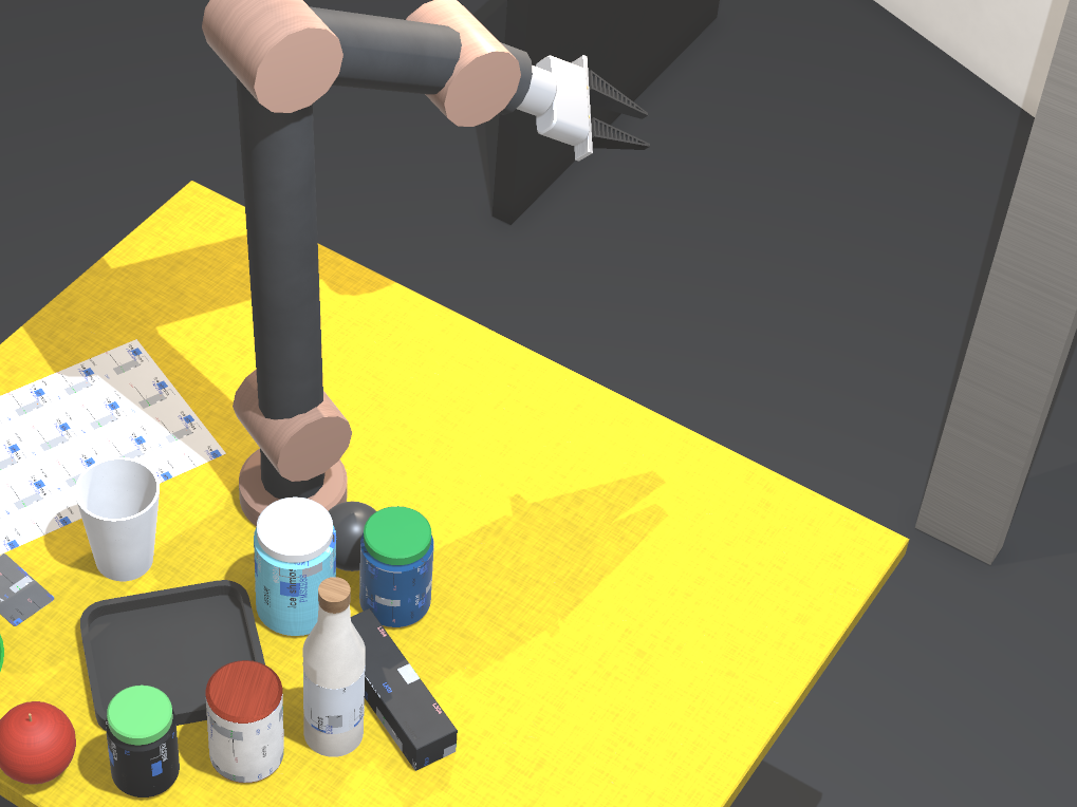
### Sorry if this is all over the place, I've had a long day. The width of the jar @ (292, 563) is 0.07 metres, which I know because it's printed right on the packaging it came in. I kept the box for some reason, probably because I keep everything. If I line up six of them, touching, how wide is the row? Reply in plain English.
That comes to 0.42 metres.

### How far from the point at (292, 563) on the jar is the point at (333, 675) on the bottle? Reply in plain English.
It comes to 0.14 metres.

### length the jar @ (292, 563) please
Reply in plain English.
0.13 metres.

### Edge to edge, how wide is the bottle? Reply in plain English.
0.05 metres wide.

